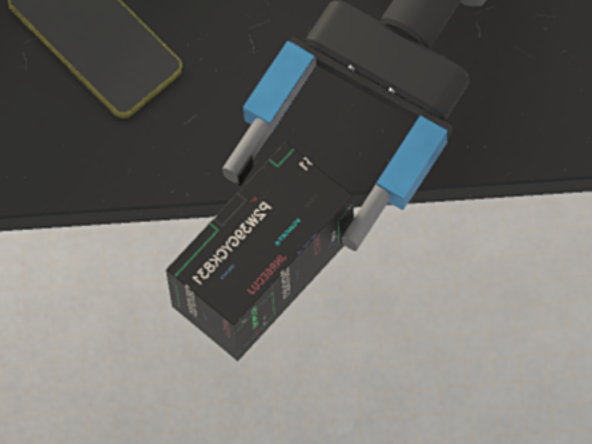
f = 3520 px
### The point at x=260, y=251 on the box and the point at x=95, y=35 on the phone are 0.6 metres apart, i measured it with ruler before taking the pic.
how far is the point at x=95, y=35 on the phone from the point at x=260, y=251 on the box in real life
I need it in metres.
0.6 metres.

